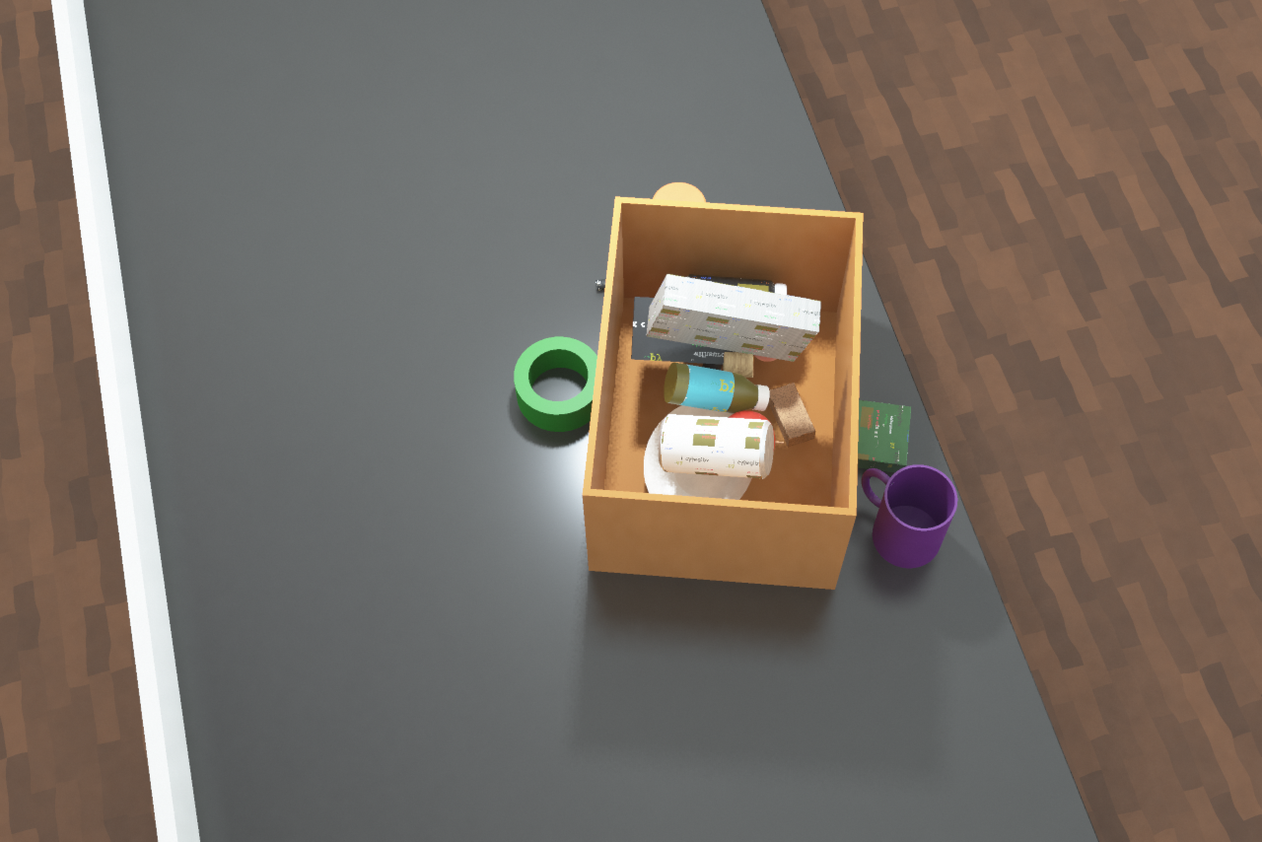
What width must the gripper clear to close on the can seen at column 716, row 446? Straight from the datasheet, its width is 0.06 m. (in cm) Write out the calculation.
True size ≈ 6.0 cm (from the question)
There's nothing to calculate: the width is 6.0 cm.
